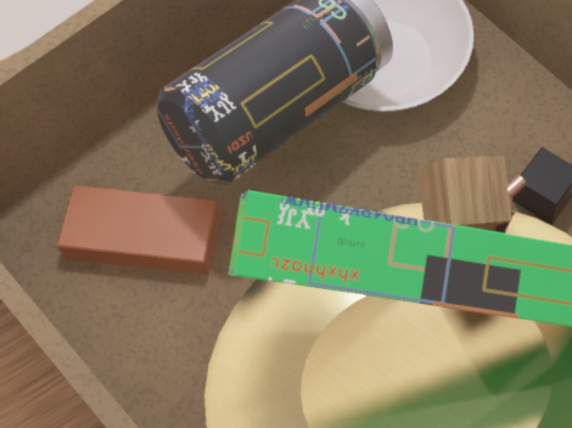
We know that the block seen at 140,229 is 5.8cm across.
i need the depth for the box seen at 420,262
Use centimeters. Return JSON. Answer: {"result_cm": 73.5}
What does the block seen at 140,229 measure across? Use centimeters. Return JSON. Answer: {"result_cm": 5.8}
